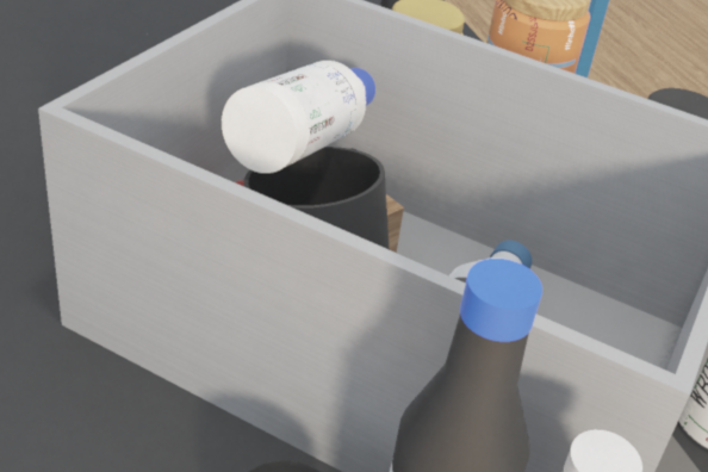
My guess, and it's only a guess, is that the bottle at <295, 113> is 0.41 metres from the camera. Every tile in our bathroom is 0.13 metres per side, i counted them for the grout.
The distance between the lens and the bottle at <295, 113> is 0.57 metres.
